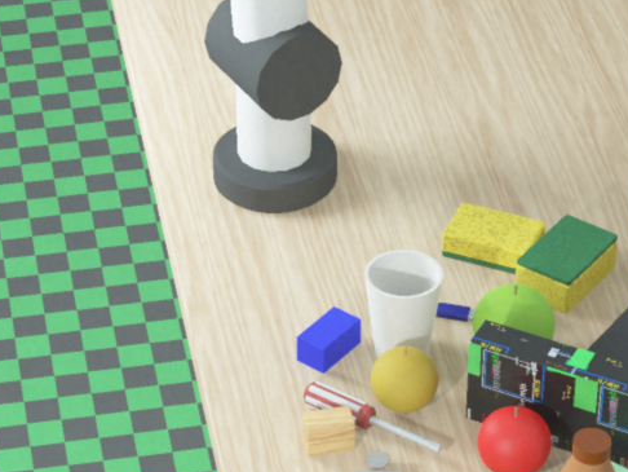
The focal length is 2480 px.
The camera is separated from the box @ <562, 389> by 211 cm.
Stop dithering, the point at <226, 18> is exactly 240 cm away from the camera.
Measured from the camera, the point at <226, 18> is 240 cm away.
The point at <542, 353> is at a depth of 214 cm.
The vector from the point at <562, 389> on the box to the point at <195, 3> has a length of 82 cm.
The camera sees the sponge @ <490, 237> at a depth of 238 cm.
